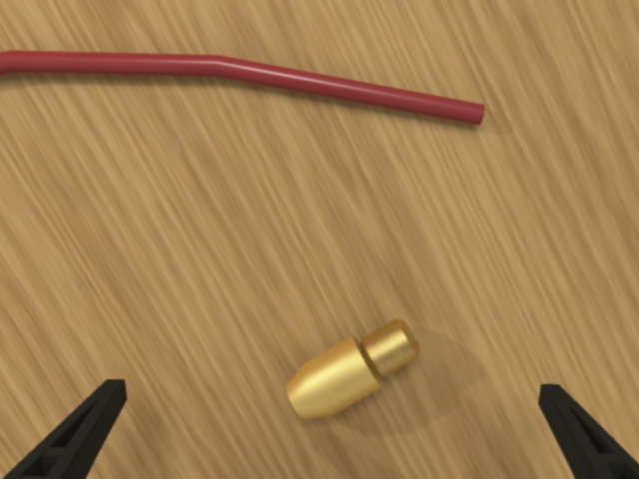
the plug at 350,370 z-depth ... 161 mm
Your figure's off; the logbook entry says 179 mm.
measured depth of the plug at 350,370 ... 179 mm
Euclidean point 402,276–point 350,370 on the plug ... 33 mm
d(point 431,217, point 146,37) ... 97 mm
